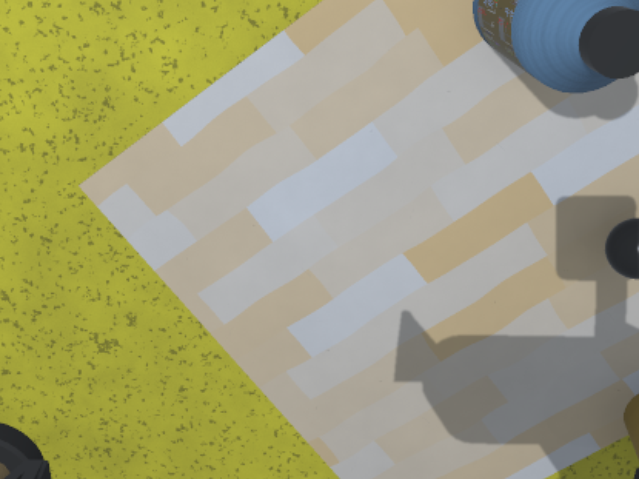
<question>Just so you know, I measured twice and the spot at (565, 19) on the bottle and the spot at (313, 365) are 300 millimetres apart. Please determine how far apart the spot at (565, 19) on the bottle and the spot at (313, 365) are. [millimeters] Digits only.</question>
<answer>300</answer>
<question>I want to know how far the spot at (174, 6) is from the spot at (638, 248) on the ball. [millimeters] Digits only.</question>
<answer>312</answer>
